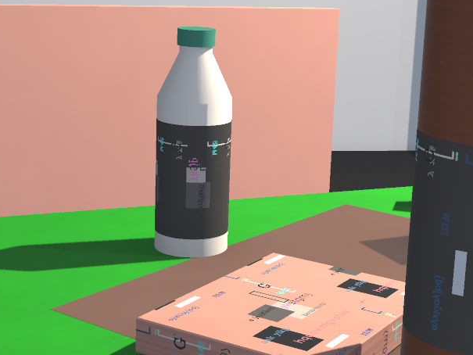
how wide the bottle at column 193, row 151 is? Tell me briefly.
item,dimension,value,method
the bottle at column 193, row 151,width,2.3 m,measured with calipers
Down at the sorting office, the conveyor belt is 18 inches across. 2.3 m can't be right. It looks like about 2.3 inches.
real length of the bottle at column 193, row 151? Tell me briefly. Maybe 7.2 inches.
